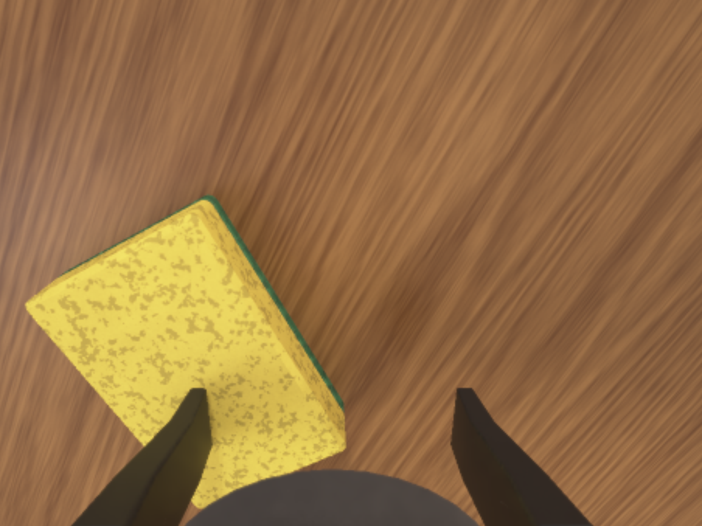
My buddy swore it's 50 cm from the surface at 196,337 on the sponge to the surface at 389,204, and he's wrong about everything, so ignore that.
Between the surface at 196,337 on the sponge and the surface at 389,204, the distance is 7.4 cm.
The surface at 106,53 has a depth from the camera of 14.3 cm.
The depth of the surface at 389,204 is 16.3 cm.
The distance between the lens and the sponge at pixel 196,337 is 14.8 cm.
